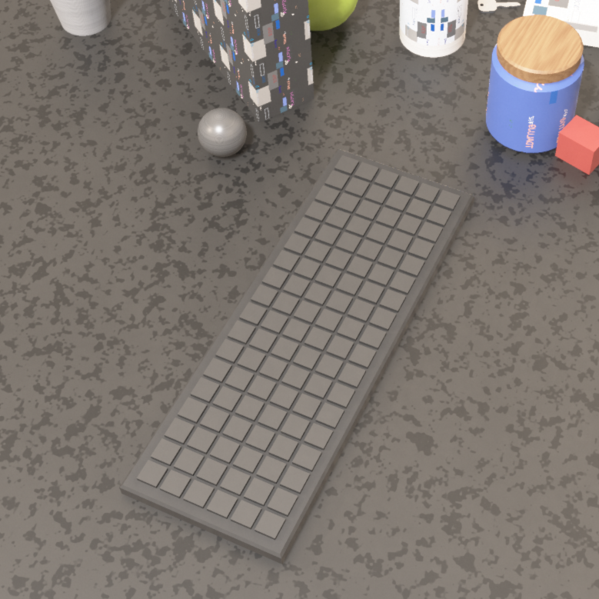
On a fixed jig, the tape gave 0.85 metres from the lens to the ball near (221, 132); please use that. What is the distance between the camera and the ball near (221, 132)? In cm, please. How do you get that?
Distance = 85.0 cm (as stated)
There's nothing to calculate: the depth is 85.0 cm.
